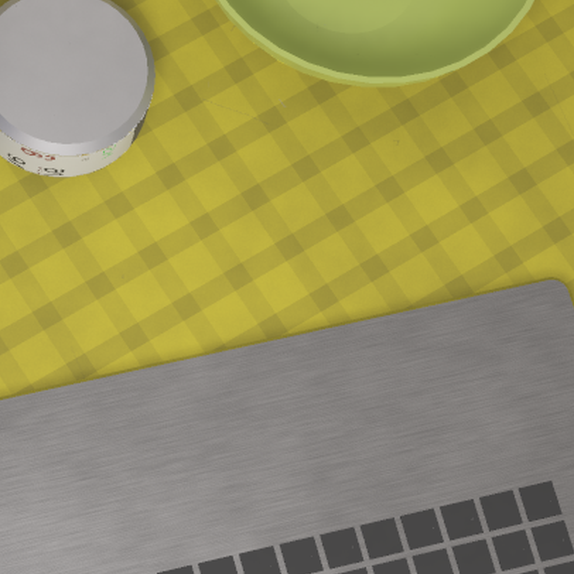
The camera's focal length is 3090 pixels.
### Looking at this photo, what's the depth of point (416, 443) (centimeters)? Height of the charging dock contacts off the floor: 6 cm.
about 141 cm

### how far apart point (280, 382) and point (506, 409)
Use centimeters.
about 10 cm

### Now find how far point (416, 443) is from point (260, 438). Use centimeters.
about 7 cm

